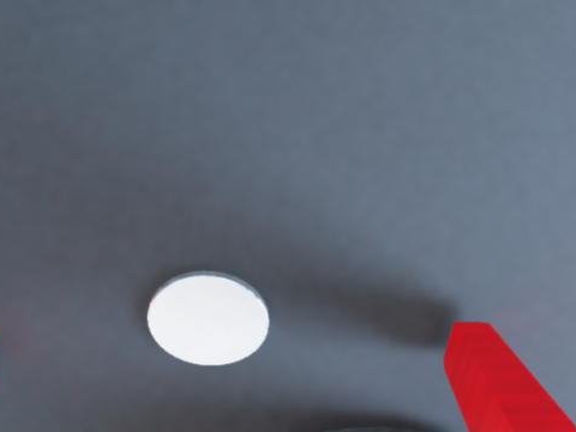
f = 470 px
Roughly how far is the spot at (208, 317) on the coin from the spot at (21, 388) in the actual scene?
50 millimeters
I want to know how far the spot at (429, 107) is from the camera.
74 millimeters
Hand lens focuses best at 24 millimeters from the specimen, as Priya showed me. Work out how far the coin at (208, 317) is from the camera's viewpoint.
92 millimeters
